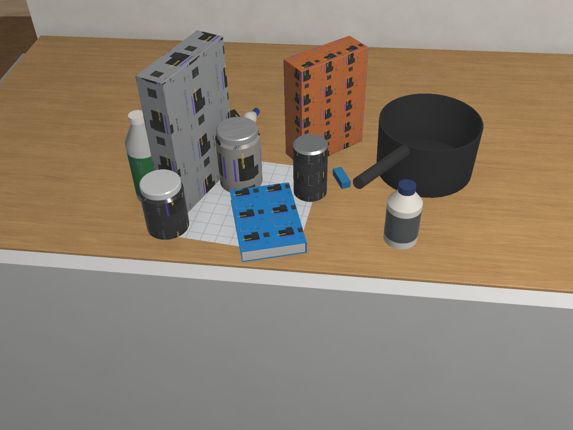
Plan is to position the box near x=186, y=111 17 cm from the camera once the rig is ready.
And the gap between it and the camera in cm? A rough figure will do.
It's 115 cm away.
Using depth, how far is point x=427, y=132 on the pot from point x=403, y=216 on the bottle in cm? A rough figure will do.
35 cm
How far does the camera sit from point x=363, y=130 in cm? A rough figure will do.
Around 146 cm.
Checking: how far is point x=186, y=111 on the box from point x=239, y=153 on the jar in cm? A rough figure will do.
They're about 14 cm apart.
